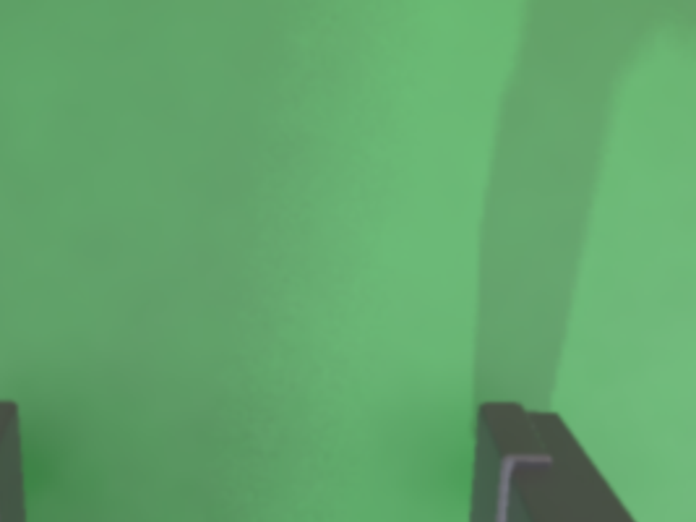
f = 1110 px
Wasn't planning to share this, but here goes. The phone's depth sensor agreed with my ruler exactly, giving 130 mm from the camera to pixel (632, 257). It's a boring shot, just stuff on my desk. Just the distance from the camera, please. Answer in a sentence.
Along the camera's viewing axis, pixel (632, 257) is 130 mm out.
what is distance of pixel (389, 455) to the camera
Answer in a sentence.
The depth of pixel (389, 455) is 125 mm.
